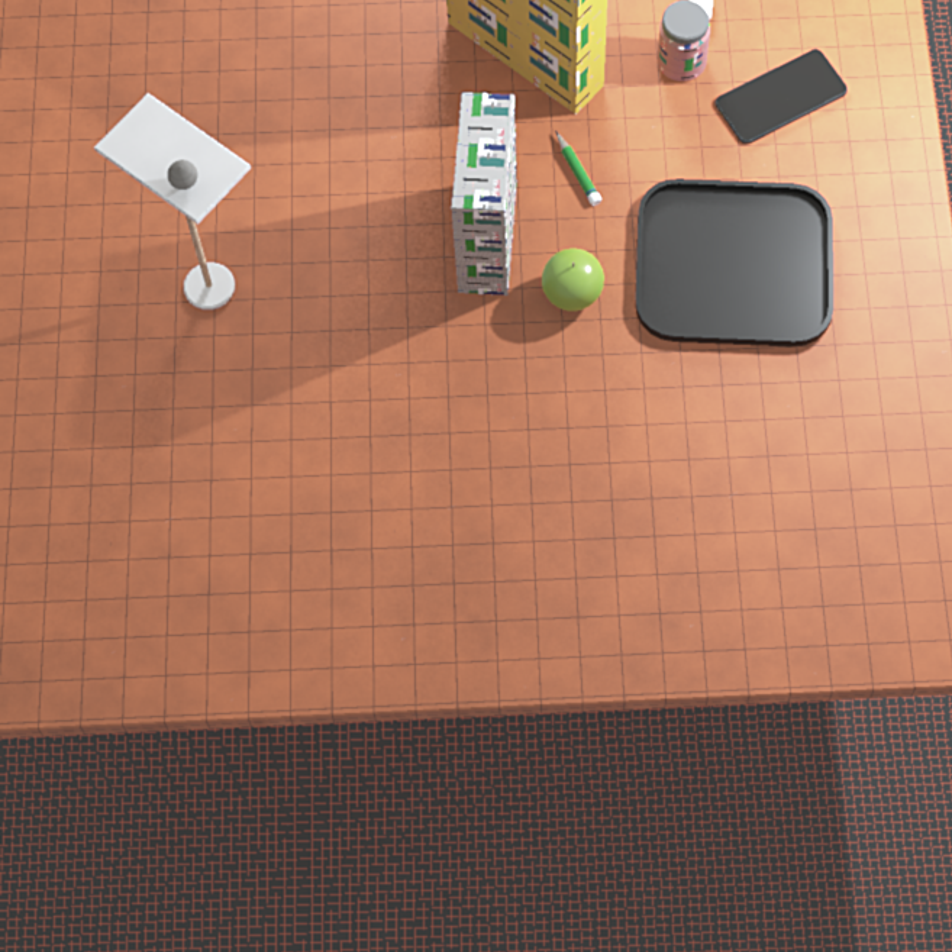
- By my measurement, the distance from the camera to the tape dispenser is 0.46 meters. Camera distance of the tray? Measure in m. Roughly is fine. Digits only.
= 2.8
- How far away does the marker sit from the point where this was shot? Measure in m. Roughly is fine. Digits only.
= 2.9
